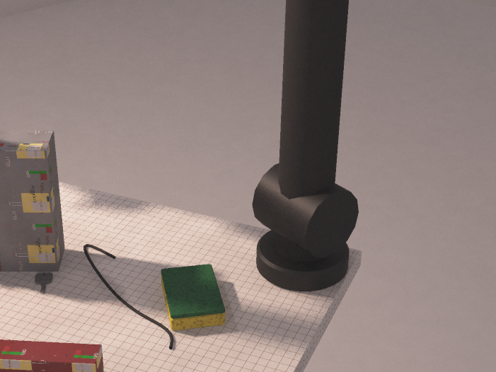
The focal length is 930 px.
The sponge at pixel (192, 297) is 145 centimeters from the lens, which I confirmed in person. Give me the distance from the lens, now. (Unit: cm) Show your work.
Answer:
Distance from the camera ≈ 145.0 cm (given)
No estimate is needed, so the answer is 145.0 cm.
